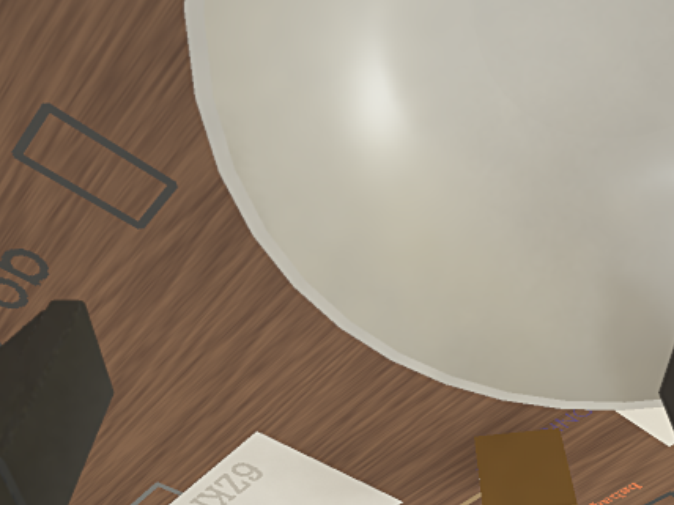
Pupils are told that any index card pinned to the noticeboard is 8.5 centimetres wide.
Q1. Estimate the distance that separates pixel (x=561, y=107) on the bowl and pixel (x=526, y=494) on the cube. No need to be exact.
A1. About 13 centimetres.

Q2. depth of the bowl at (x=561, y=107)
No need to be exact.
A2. About 17 centimetres.

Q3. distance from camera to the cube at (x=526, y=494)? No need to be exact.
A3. About 23 centimetres.

